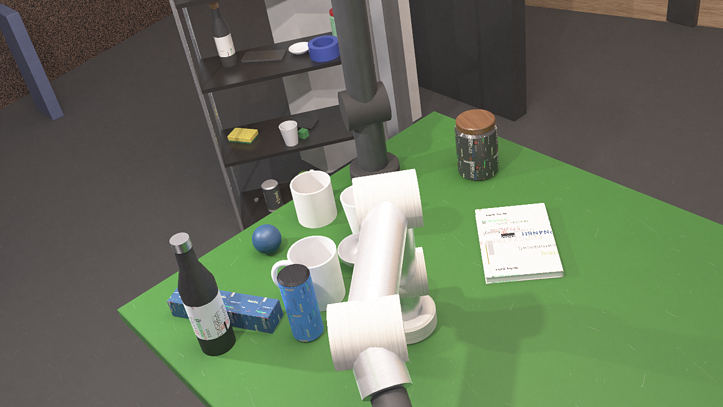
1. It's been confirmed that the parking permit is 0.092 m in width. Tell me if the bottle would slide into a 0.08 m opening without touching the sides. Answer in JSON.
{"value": true}
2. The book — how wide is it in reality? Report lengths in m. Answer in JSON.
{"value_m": 0.132}
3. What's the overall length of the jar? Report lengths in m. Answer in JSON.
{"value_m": 0.143}
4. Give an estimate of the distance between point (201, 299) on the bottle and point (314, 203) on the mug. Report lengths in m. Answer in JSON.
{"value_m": 0.353}
